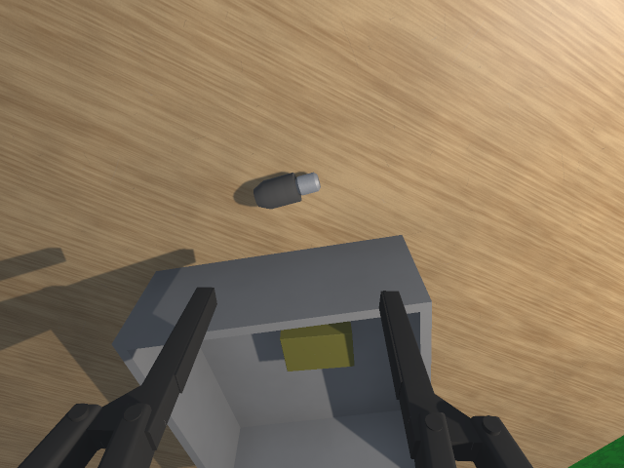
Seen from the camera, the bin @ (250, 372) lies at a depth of 31.9 centimeters.
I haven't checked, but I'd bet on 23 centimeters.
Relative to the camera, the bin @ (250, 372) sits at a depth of 31.9 centimeters.
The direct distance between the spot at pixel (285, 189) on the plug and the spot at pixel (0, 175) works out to 18.2 centimeters.
